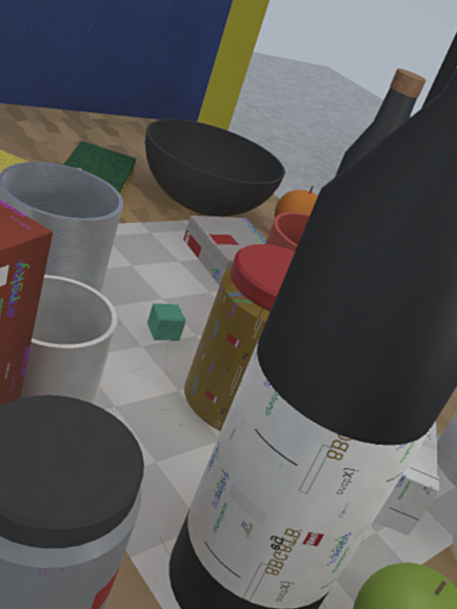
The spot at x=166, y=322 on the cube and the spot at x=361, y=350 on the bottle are 308 mm apart.
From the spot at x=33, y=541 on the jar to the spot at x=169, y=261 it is 440 mm.
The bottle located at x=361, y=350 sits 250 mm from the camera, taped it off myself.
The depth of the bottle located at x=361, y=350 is 250 mm.
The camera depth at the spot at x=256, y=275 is 429 mm.
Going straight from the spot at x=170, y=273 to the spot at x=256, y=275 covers 225 mm.
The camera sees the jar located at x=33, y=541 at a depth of 245 mm.
